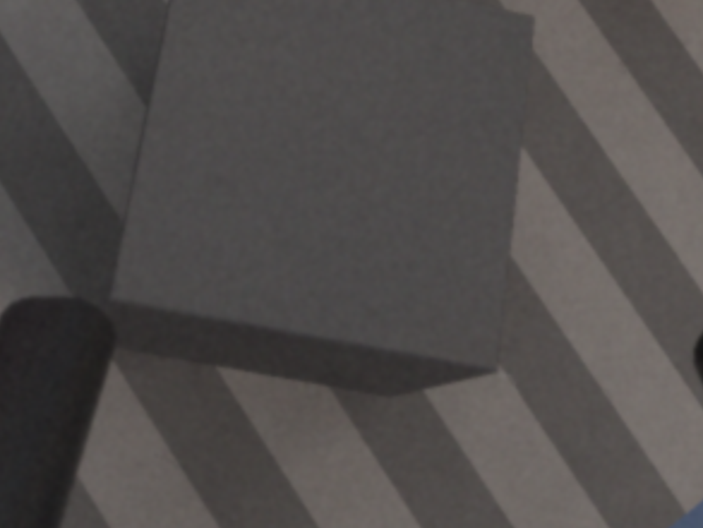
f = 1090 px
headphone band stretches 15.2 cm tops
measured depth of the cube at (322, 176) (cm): 15.3
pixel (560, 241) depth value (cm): 22.1
